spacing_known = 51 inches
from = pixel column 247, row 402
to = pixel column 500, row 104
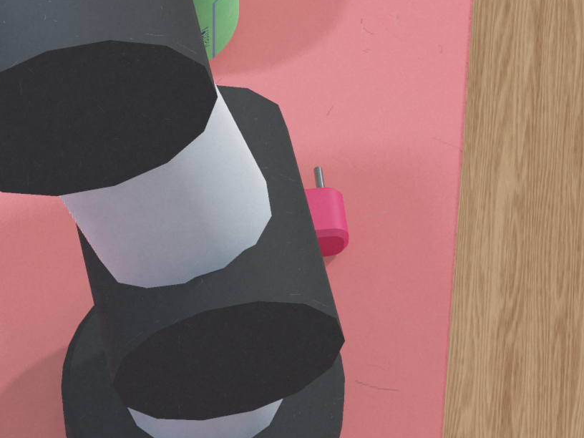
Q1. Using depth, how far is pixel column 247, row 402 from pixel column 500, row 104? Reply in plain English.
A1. A string stretched from pixel column 247, row 402 to pixel column 500, row 104 would measure 51 inches.

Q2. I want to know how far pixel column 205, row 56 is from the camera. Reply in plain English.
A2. Relative to the camera, pixel column 205, row 56 sits at a depth of 45.3 inches.

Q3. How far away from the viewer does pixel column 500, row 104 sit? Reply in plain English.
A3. The depth of pixel column 500, row 104 is 103.8 inches.

